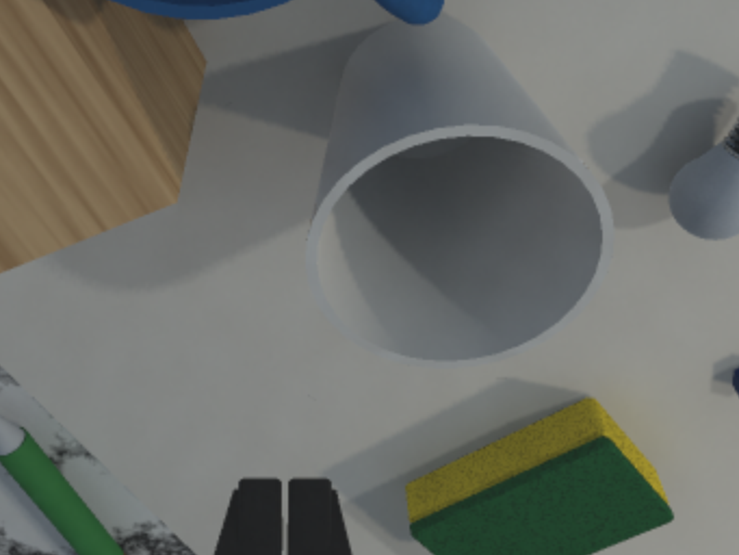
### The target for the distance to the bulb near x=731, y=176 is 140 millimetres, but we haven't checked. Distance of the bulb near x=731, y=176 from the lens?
308 millimetres.

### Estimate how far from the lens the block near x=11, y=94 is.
206 millimetres.

